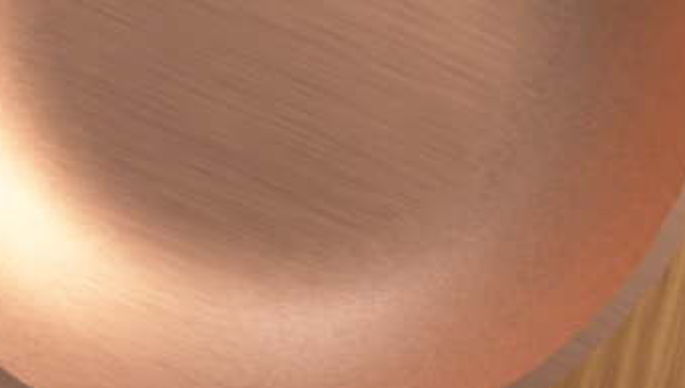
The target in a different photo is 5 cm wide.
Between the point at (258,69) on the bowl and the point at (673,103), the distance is 5 cm.
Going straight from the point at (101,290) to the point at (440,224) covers 4 cm.
